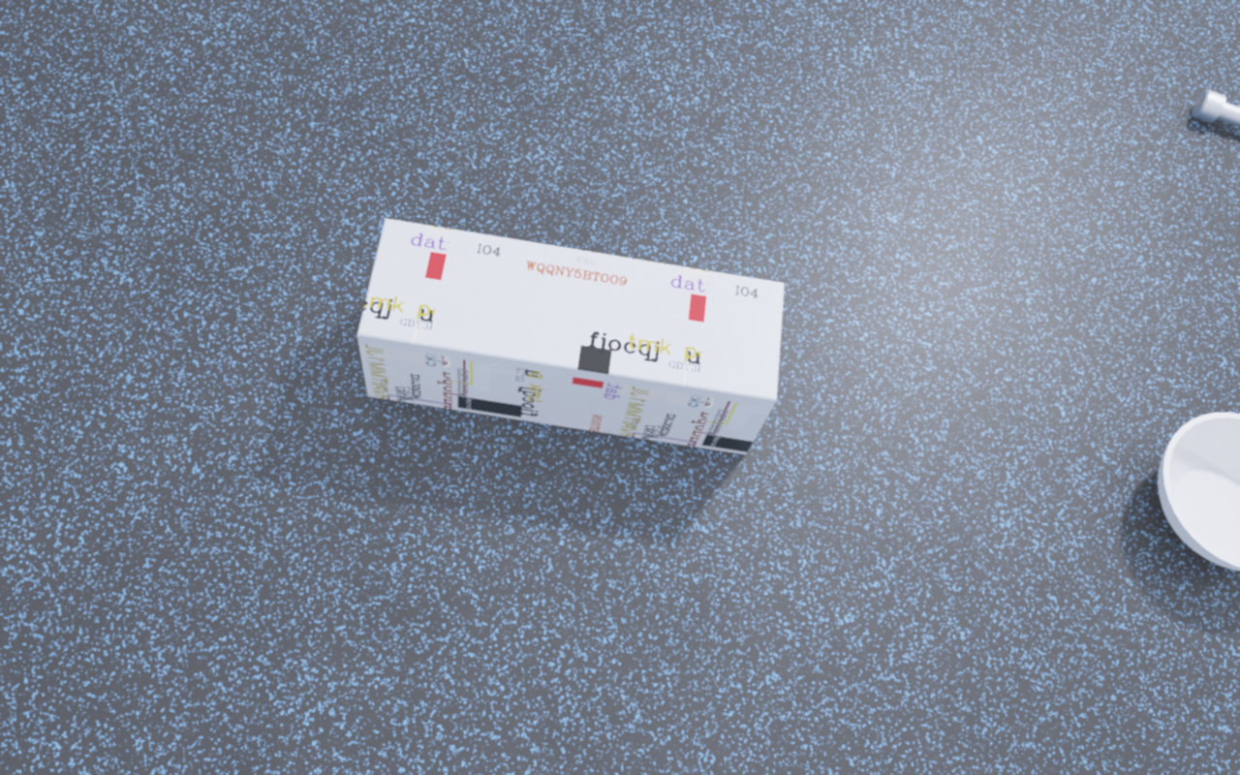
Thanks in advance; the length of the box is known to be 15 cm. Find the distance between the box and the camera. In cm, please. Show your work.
Real size = 15.0 cm (as stated)
Edge pixels: (365, 305), (778, 372)
Apparent size = sqrt((778 - 365)^2 + (372 - 305)^2) = 418 px
Focal length ≈ 1200 px
Distance = focal length * real size / apparent size = 1200 * 15.0 / 418 = 43.1 cm
